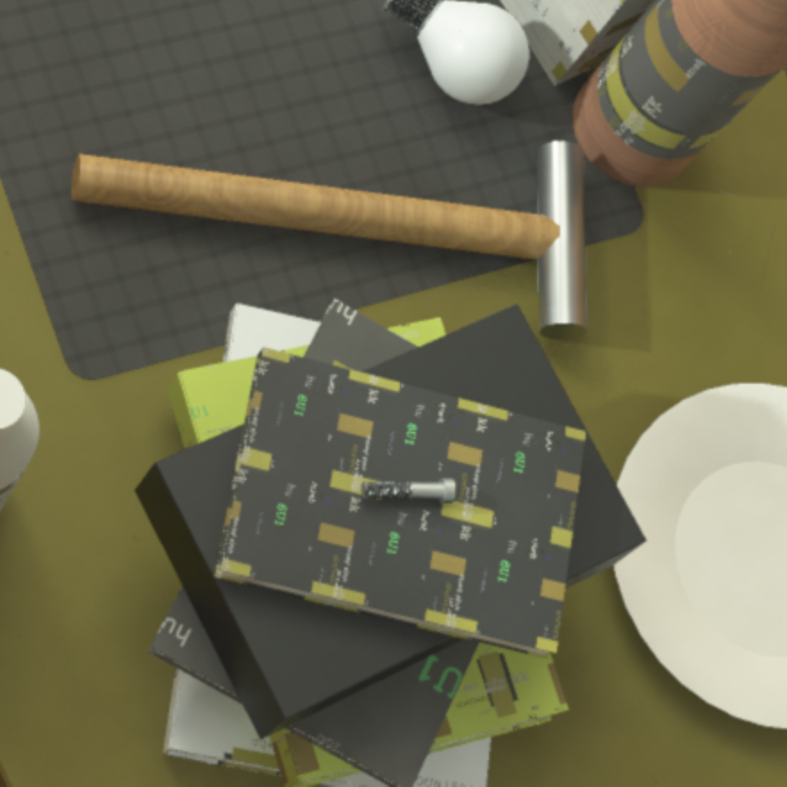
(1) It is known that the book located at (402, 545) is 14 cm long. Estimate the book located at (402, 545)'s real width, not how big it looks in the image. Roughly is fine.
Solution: 10 cm
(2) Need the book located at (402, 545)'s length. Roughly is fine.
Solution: 14 cm
